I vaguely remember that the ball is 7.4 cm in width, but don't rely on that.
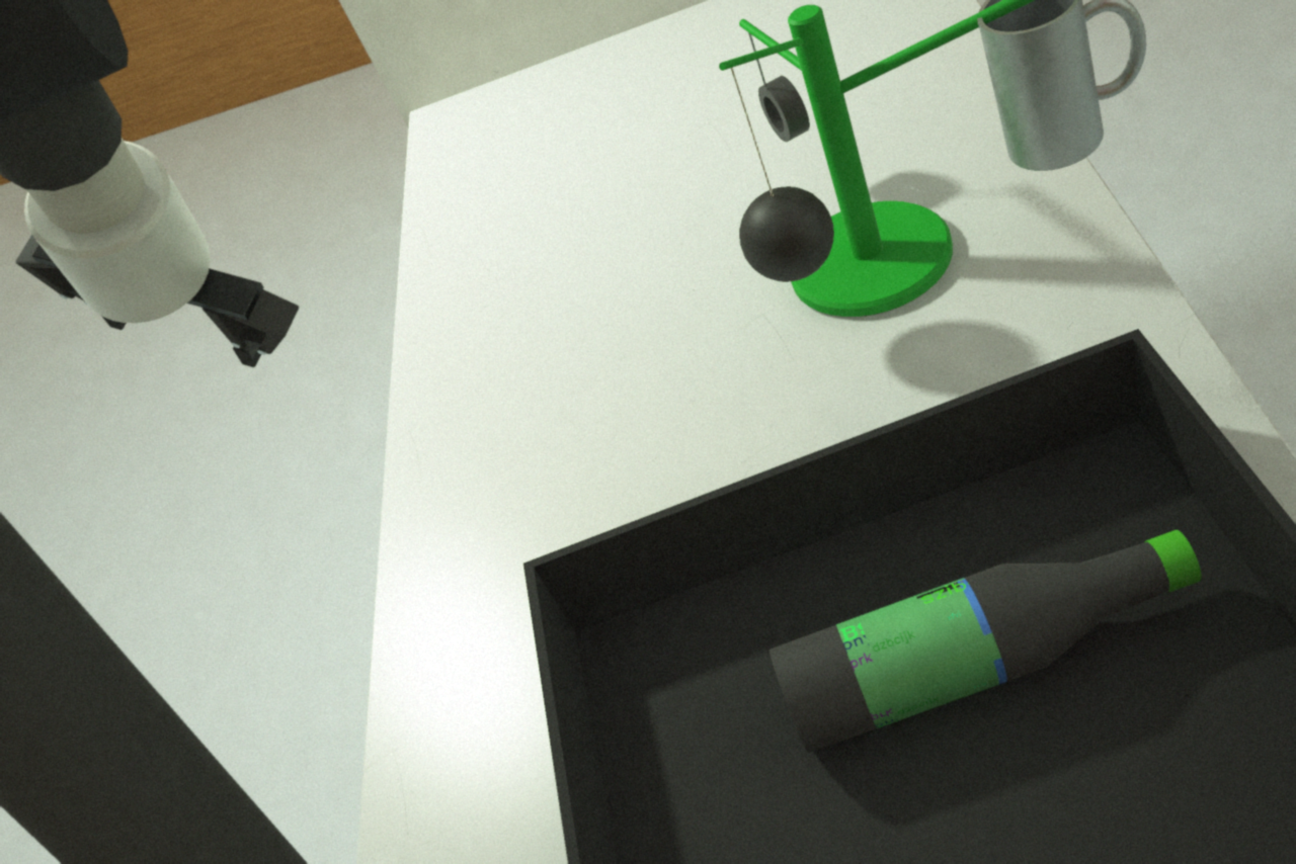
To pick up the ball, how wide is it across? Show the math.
Distance from the camera ≈ 86.1 cm
Edge pixels: (753, 267), (820, 200)
Apparent size = √((820 - 753)² + (267 - 200)²) = 95 px
Focal length ≈ 1250 px
Actual size = distance from the camera · apparent size / focal length = 86.1 · 95 / 1250 = 6.5 cm
